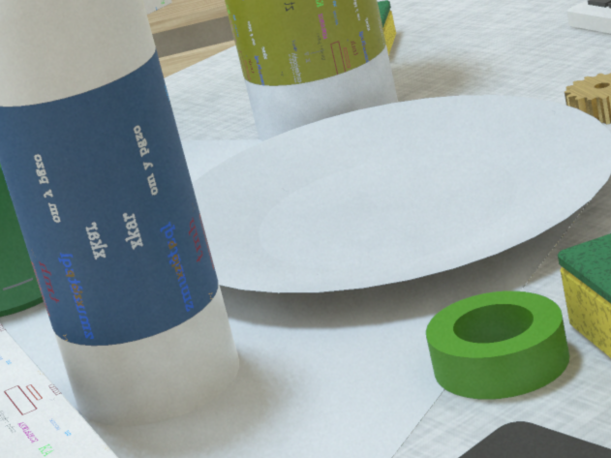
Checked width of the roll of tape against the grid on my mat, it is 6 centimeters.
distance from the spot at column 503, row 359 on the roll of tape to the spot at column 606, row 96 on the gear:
31.8 centimeters.
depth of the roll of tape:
67.5 centimeters.
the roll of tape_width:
6 centimeters.
